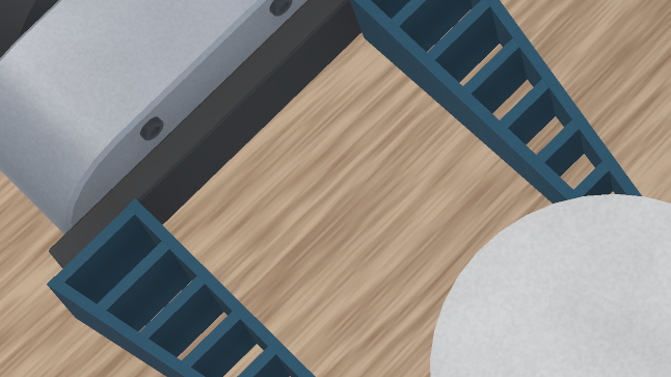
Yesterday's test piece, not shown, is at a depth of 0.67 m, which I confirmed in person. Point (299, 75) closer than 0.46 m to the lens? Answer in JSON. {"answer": false}
